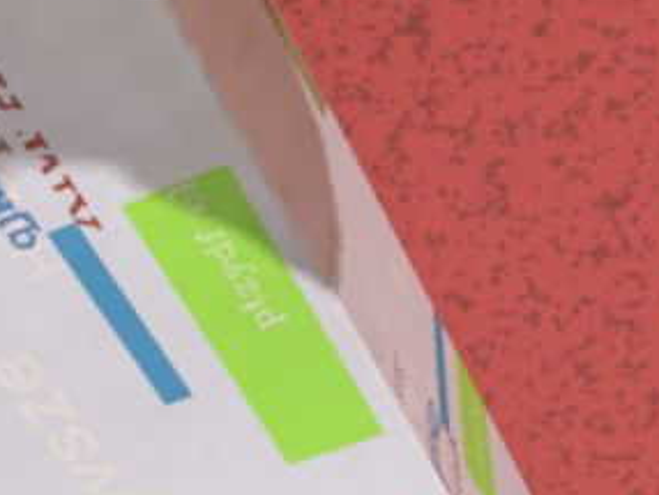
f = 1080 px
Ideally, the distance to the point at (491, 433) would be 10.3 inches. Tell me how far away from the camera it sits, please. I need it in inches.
8.7 inches
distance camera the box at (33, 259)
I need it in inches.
5.9 inches
